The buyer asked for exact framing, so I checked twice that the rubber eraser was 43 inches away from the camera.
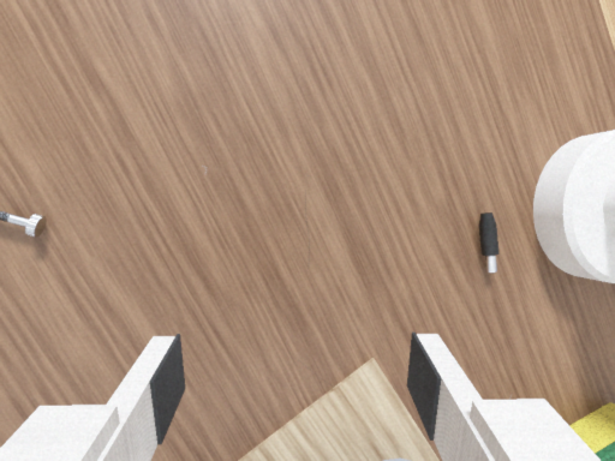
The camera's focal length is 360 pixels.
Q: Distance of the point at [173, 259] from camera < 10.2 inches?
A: Yes
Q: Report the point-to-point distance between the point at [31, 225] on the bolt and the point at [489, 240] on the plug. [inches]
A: 8.8 inches
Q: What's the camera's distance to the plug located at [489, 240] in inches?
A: 8.1 inches
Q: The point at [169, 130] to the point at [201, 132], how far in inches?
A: 0.6 inches
